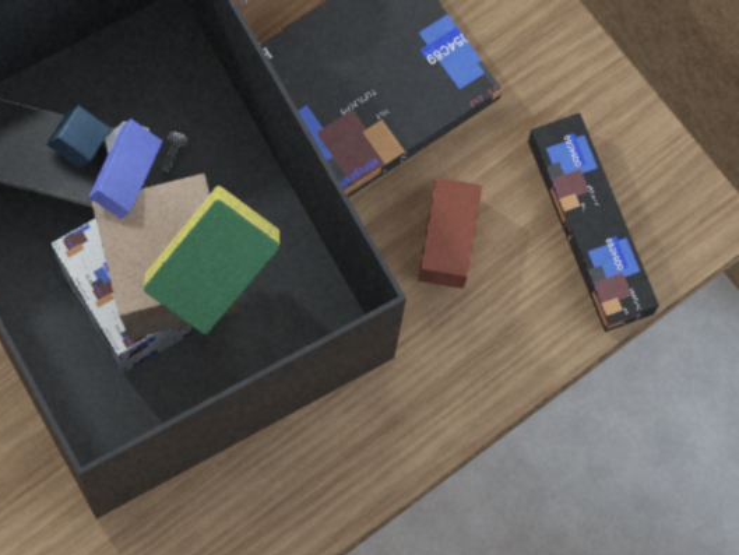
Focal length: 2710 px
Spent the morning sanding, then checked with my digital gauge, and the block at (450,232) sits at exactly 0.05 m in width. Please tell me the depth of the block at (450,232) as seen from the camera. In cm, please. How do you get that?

Real span ≈ 5.0 cm (as stated)
Edges: (426, 229), (473, 237)
Span in pixels = √((473 - 426)² + (237 - 229)²) = 48 px
Depth = focal length · real span / span in pixels = 2710 · 5.0 / 48 = 282.3 cm
